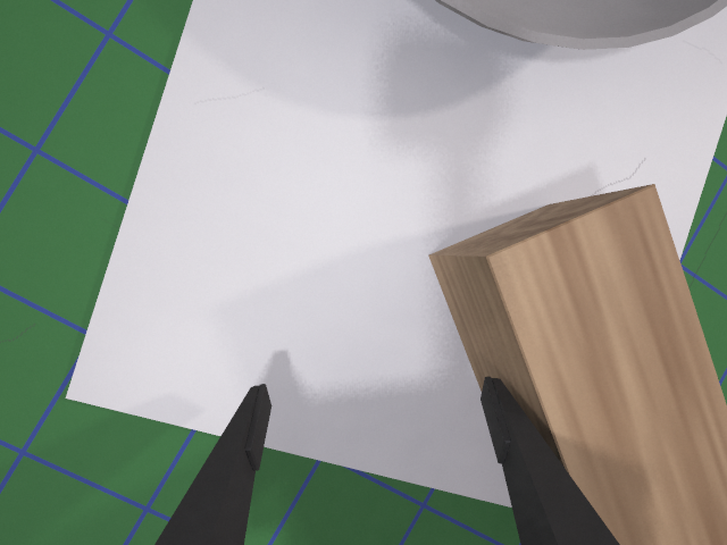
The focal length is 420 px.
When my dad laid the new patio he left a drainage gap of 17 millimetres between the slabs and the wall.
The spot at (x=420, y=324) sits 154 millimetres from the camera.
